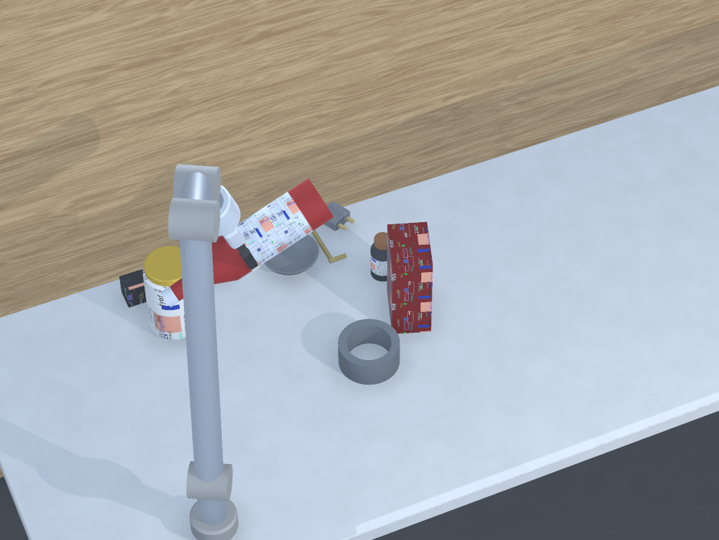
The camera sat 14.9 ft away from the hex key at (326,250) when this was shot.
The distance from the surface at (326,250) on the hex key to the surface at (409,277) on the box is 1.1 ft.
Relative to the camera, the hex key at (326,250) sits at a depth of 14.9 ft.
